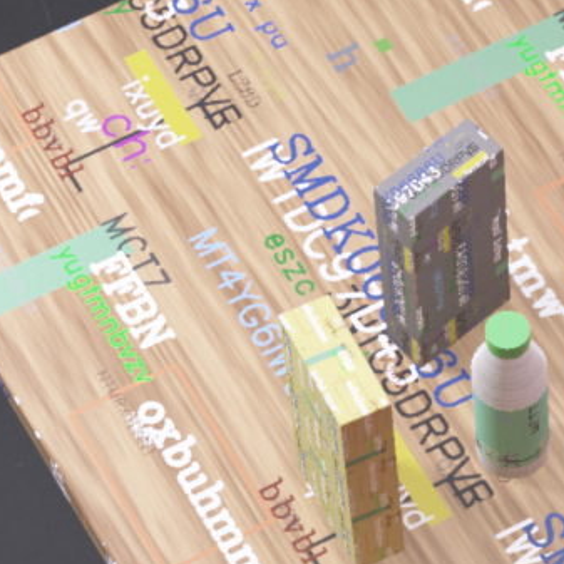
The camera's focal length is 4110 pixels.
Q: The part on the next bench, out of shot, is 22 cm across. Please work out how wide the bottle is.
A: I'd estimate 5 cm.
